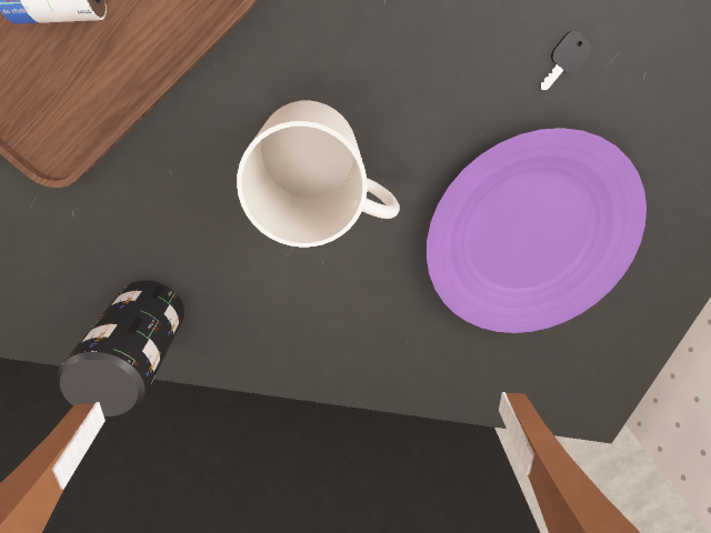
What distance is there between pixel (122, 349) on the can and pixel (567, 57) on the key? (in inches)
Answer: 17 inches
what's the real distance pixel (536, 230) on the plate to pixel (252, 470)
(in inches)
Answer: 21.4 inches
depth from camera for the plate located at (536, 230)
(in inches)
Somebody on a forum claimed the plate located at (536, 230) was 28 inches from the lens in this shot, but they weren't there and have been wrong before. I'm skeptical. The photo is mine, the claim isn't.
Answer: 17.6 inches
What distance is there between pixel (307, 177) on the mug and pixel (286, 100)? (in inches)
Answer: 2.6 inches
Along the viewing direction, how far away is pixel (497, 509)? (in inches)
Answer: 29.1 inches
